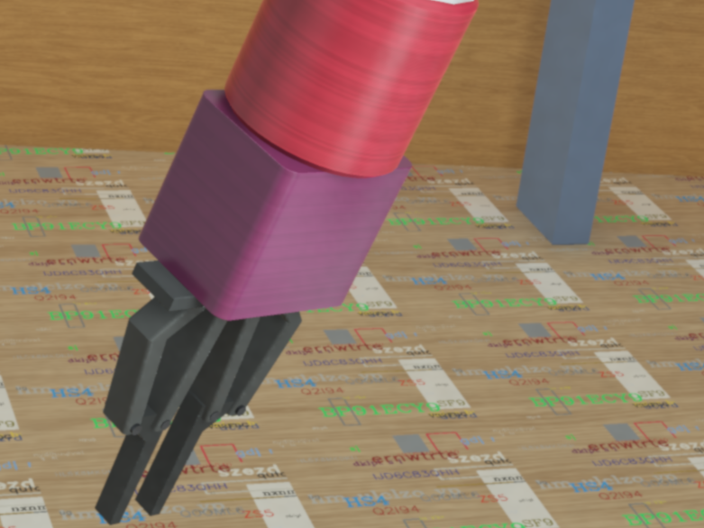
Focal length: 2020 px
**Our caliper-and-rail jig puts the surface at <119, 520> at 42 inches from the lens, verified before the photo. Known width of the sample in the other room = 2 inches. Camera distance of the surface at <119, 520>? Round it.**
42 inches

